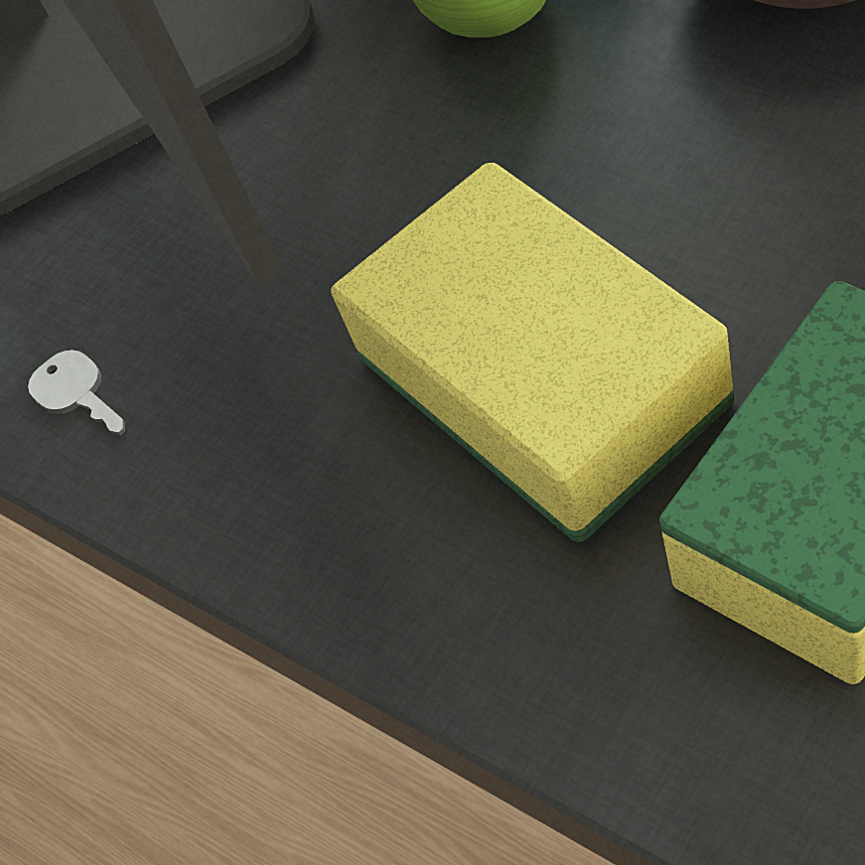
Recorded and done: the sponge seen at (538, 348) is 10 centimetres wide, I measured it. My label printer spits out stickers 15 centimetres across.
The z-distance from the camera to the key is 67 centimetres.
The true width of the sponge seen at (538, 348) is 10 centimetres.
